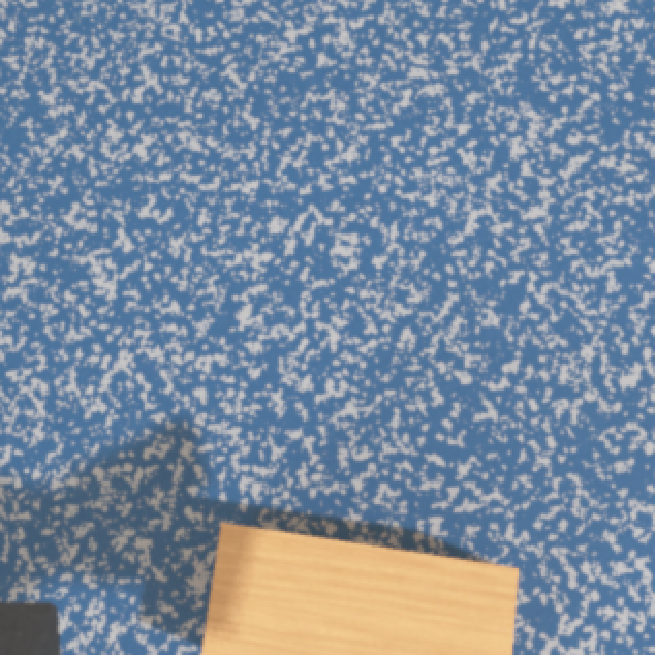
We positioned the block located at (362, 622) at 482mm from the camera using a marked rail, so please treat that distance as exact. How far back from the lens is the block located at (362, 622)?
The block located at (362, 622) has a depth from the camera of 482mm.

